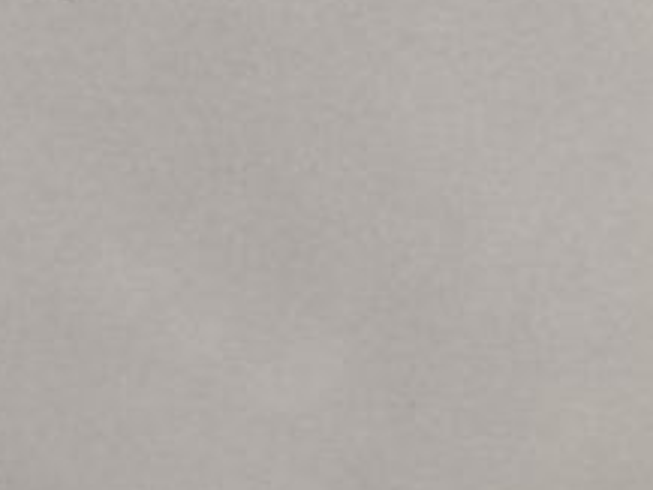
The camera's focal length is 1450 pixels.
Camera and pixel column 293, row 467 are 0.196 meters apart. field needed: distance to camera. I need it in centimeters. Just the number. 19.6
